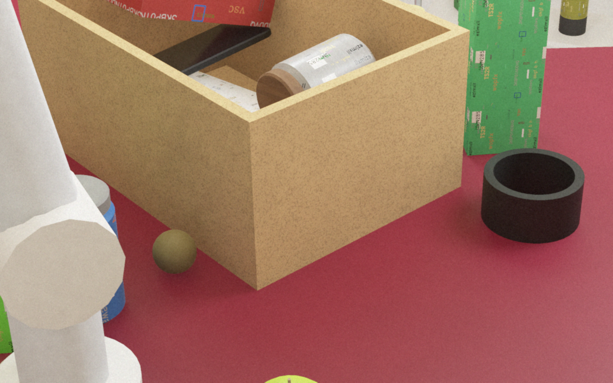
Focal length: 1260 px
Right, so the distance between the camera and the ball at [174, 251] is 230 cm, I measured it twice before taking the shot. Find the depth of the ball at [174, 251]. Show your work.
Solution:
Depth = 230.0 cm (from the question)
Answer: 230.0 cm
